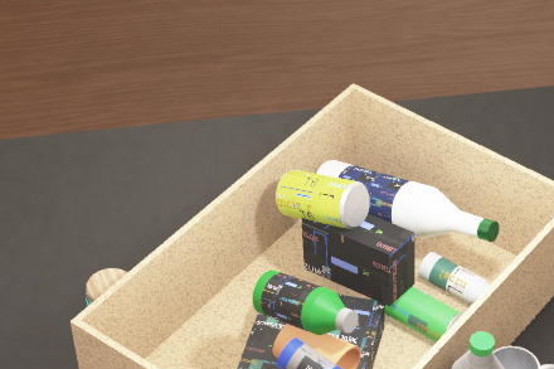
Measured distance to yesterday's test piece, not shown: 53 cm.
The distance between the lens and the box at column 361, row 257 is 203 cm.
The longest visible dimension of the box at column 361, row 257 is 17 cm.
